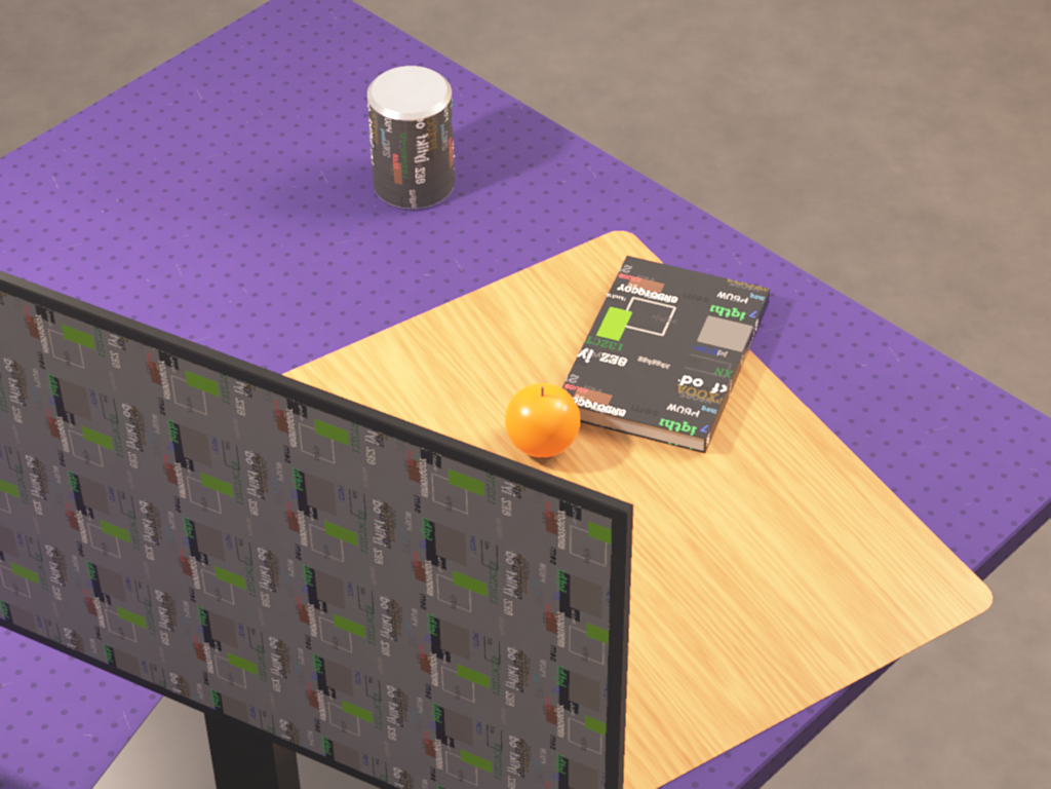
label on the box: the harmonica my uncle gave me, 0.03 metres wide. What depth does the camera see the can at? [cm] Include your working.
True size ~ 7.2 cm
Edges: (370, 140), (452, 135)
Apparent size = sqrt((452 - 370)**2 + (140 - 135)**2) = 82 px
Focal length ~ 2440 px
Distance from the camera = focal length * true size / apparent size = 2440 * 7.2 / 82 = 214.2 cm
